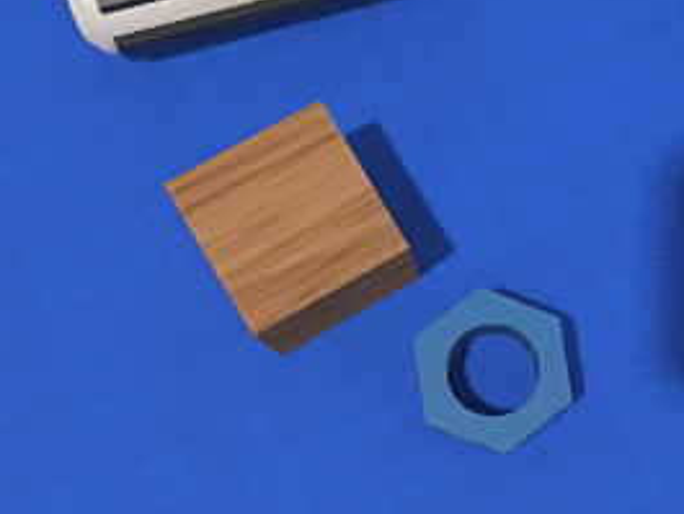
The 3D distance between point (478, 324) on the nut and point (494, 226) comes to 0.025 metres.
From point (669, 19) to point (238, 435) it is 0.113 metres.
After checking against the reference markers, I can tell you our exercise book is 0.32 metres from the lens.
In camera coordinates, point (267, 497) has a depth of 0.242 metres.
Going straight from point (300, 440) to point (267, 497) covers 0.012 metres.
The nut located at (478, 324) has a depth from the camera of 0.23 metres.
